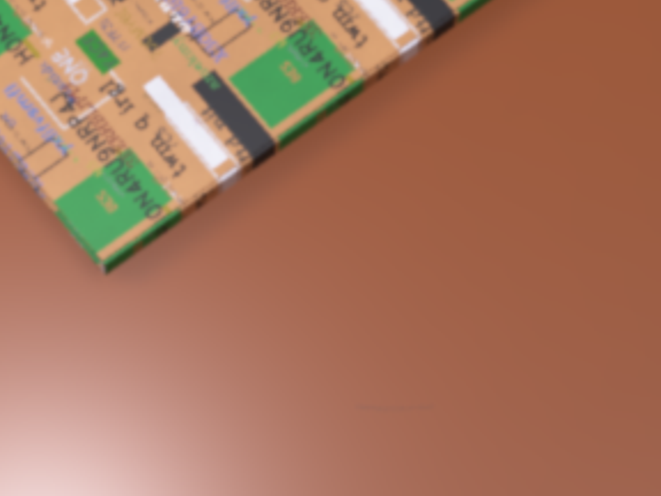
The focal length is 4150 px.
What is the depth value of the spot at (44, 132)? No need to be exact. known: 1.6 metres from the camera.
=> 1.6 metres
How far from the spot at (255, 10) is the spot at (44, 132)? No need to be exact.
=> 0.1 metres
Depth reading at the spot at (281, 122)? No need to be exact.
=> 1.6 metres
